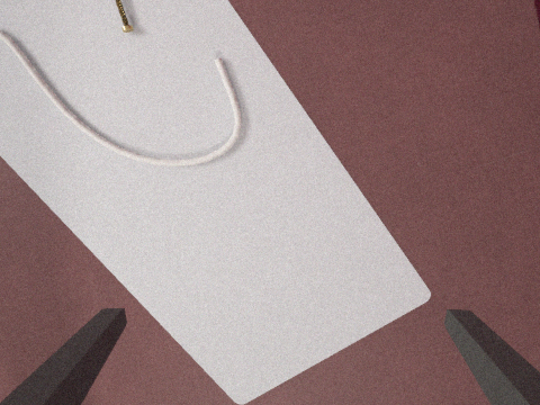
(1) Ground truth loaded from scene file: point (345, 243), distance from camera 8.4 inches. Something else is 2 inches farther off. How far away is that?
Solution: 10.4 inches
